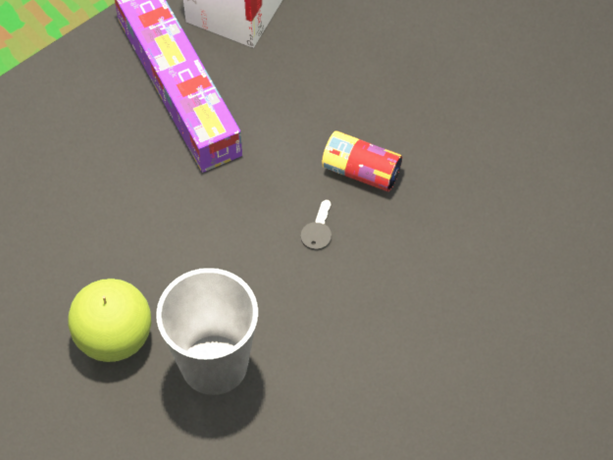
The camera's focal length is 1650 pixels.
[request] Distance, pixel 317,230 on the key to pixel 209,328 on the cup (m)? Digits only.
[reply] 0.13
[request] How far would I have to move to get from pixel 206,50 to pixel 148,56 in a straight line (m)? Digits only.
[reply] 0.07
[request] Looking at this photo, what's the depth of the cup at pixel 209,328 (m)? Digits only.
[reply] 1.33
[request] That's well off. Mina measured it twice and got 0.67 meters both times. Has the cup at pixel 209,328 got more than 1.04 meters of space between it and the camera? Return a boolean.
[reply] False
